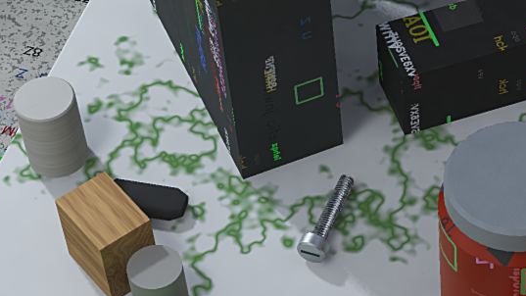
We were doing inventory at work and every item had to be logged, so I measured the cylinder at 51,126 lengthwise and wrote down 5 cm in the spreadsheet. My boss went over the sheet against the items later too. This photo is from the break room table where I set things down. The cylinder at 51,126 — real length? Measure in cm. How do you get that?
Physical span ≈ 5.0 cm (your figure)
Answer: 5.0 cm
